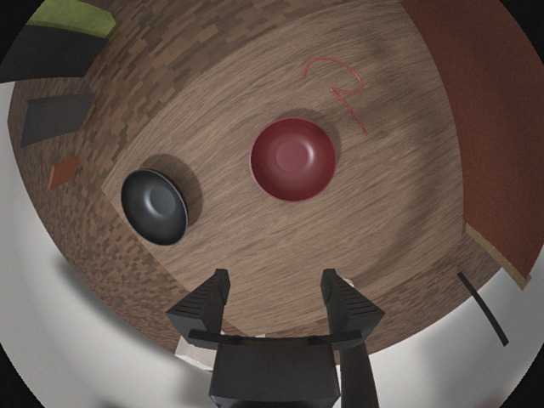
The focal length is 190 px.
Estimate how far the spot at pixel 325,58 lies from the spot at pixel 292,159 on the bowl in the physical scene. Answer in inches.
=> About 7.9 inches
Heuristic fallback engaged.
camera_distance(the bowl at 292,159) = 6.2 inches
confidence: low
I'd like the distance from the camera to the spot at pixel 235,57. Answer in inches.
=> About 10.4 inches
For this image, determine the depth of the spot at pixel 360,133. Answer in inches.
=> About 12.4 inches
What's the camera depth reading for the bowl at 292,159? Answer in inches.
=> About 13.4 inches
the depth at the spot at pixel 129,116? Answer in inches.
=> About 42.1 inches
